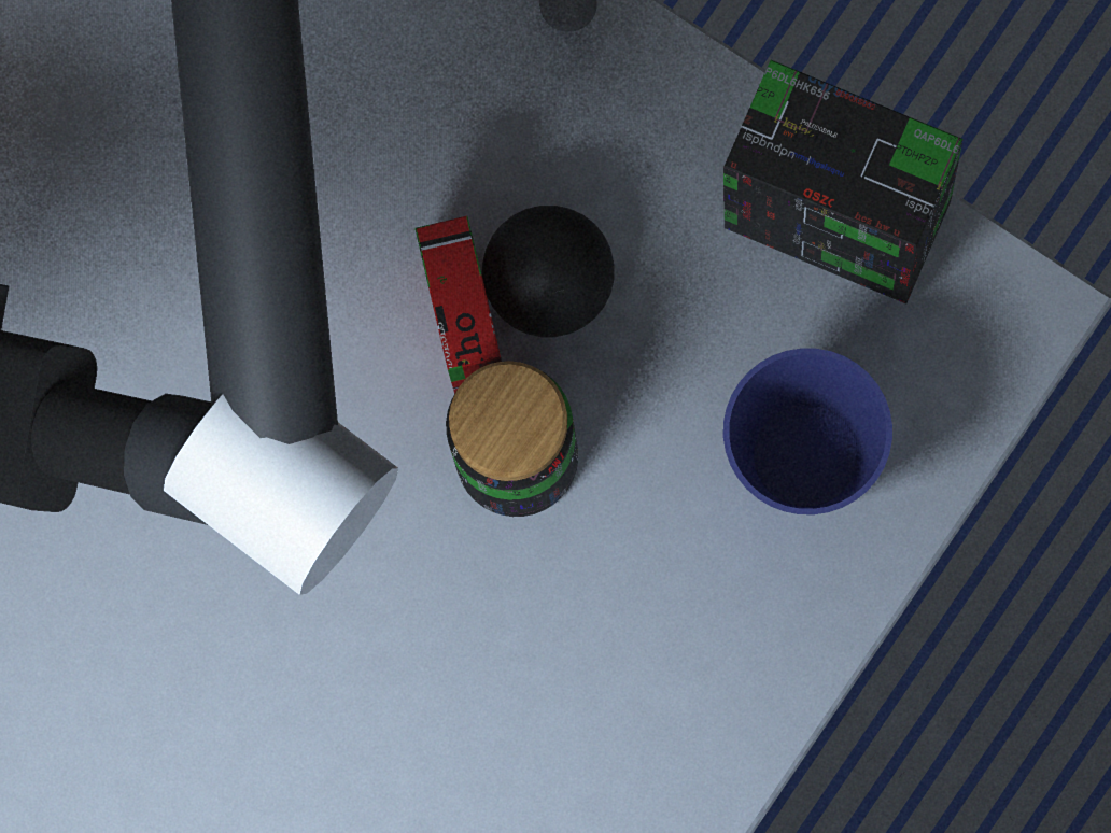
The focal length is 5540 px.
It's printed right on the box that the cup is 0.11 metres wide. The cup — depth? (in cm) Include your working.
Physical size = 11.0 cm (from the question)
Edge pixels: (723, 431), (891, 431)
Size in the image = 891 - 723 = 168 px
Distance = focal length · physical size / size in the image = 5540 · 11.0 / 168 = 362.7 cm
